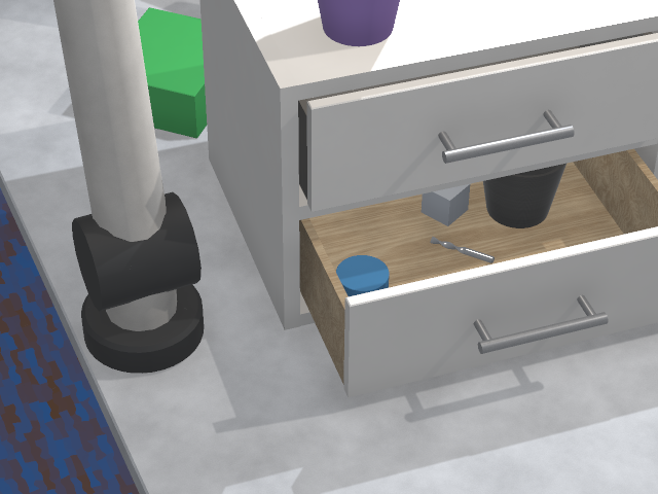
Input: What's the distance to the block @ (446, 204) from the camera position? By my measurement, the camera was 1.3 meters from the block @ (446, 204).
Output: 1.3 meters
